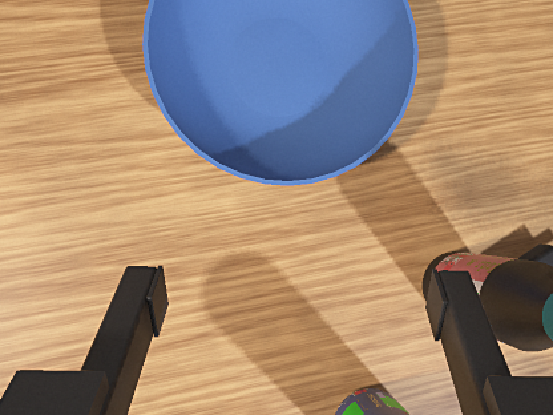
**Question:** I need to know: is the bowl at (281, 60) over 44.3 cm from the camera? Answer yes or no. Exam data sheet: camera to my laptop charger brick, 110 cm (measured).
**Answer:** no

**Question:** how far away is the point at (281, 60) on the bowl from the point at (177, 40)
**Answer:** 7.3 cm

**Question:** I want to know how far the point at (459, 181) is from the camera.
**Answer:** 39.5 cm

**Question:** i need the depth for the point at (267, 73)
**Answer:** 38 cm

